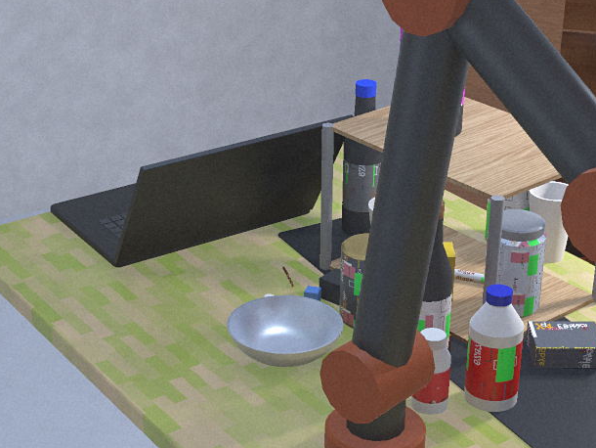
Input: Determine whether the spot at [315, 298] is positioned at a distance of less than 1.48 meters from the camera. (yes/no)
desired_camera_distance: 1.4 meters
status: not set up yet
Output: No.
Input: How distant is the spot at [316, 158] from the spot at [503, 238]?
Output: Approximately 0.35 meters.
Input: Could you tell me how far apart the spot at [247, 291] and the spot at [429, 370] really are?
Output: Approximately 0.44 meters.
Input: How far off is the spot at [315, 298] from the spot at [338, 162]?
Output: Approximately 0.5 meters.
